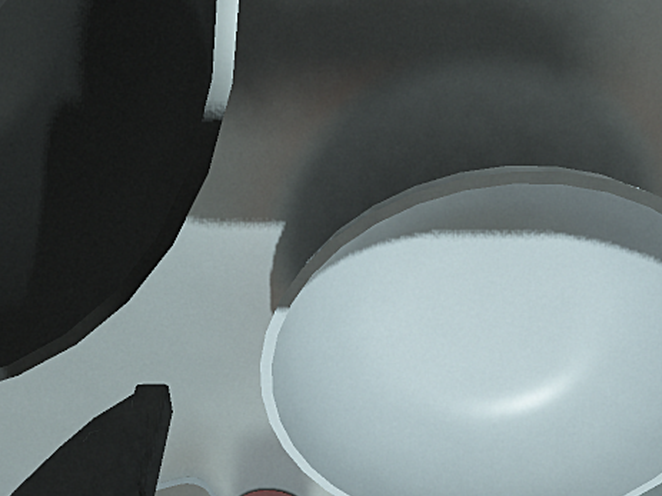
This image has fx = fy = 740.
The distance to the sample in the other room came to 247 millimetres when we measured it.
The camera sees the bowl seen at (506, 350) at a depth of 226 millimetres.
